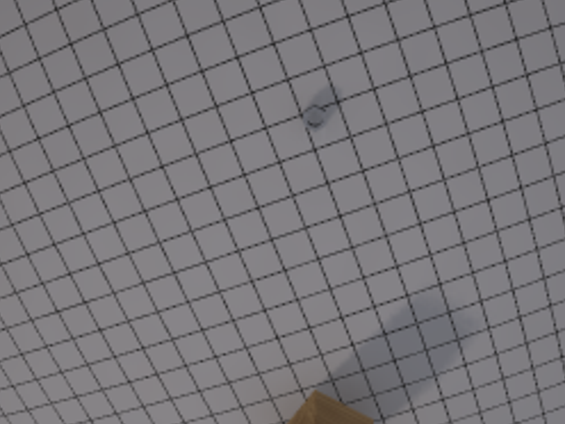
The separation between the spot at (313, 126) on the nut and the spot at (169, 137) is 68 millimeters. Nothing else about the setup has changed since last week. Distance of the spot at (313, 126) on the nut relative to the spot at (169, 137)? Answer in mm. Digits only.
68

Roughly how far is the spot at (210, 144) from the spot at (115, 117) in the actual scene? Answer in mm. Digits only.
48

